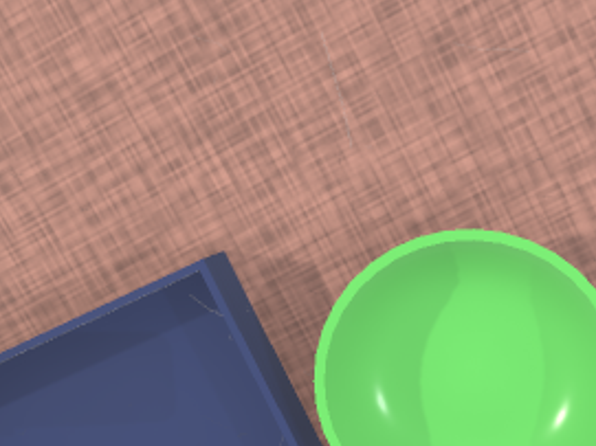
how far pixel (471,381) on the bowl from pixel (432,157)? about 2.7 inches
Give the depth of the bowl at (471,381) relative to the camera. about 10.1 inches
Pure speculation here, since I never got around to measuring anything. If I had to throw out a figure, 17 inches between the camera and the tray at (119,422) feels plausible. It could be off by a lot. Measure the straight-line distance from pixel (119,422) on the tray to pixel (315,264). about 3.2 inches
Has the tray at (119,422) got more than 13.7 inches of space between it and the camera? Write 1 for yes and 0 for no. 0
